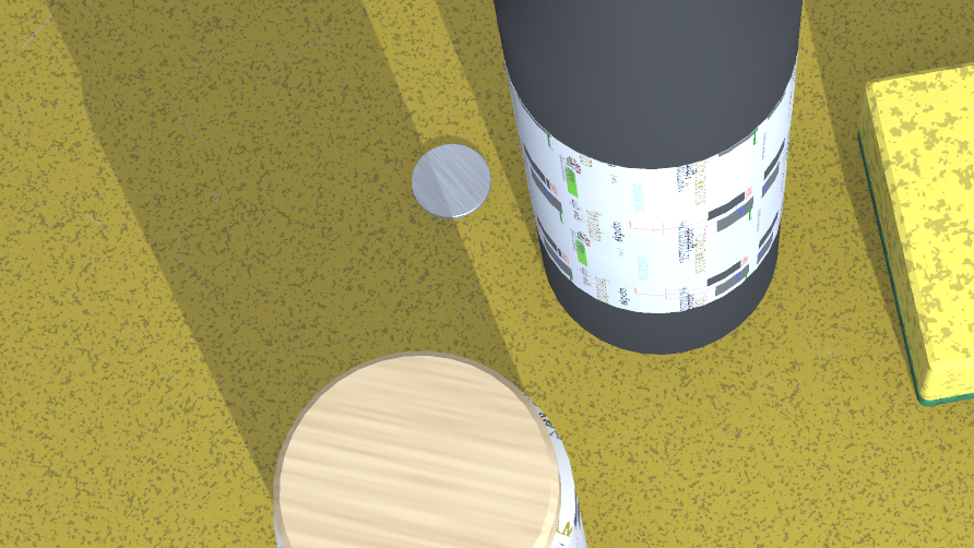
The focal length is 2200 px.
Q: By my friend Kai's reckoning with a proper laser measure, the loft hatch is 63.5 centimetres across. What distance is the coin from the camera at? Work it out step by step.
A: Physical size ~ 2.5 cm
Endpoints: (412, 181), (490, 181)
Size in the image = 490 - 412 = 78 px
Depth = focal length * physical size / size in the image = 2200 * 2.5 / 78 = 70.5 cm
